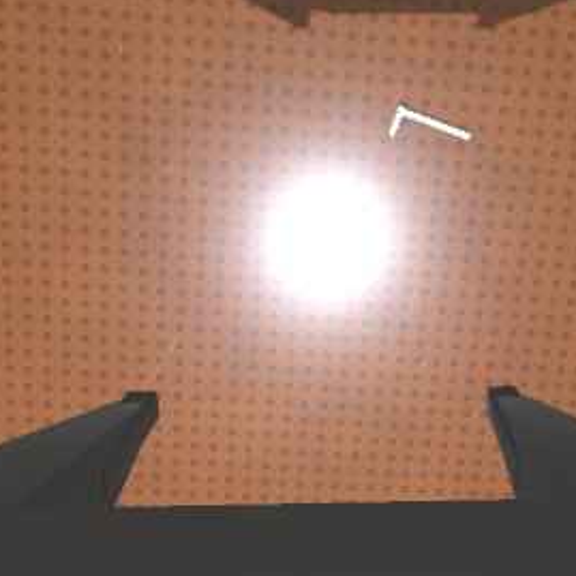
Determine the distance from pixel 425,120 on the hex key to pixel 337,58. That's roughly 7.3 centimetres.
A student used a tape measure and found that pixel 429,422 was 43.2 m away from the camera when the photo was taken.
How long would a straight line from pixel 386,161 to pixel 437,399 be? That's roughly 18.7 centimetres.
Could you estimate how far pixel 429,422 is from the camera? It looks closer to 43.2 centimetres, so I'd double-check that 43.2 m.
